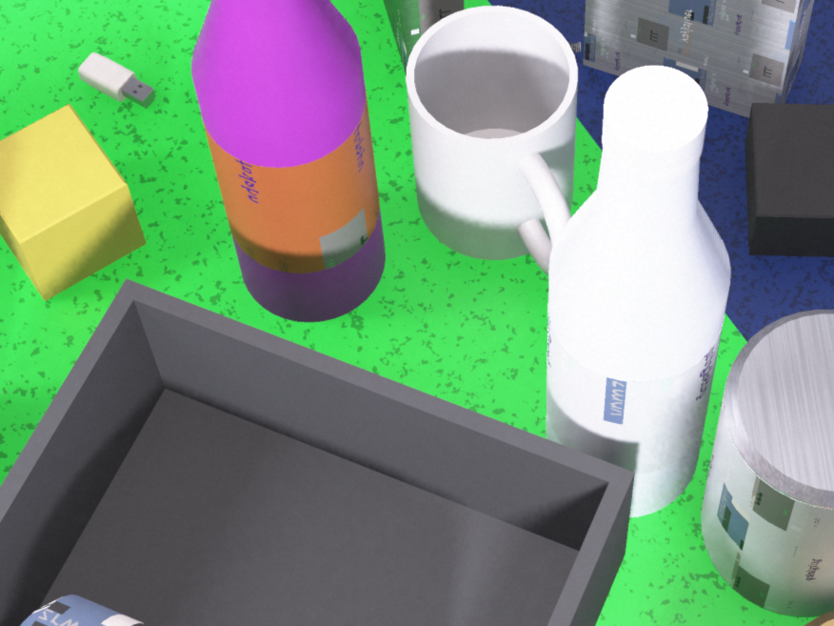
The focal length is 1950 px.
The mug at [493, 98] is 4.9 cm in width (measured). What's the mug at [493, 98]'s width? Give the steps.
Physical span = 4.9 cm (your figure)
No estimate is needed, so the answer is 4.9 cm.
